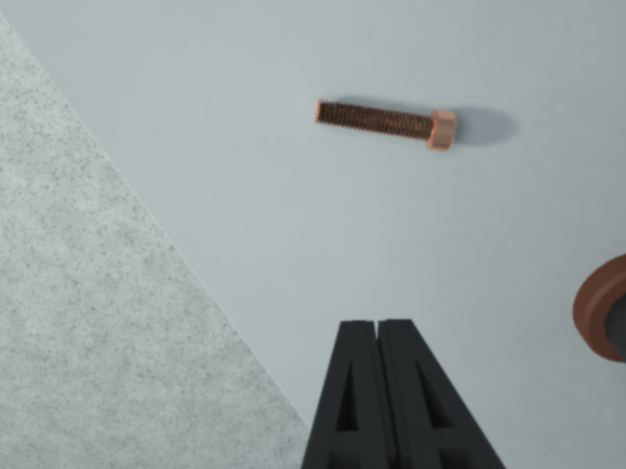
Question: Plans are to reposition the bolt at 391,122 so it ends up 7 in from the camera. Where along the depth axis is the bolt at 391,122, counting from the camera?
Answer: 12.5 in.

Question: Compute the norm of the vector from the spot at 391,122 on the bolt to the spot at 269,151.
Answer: 3.2 in.

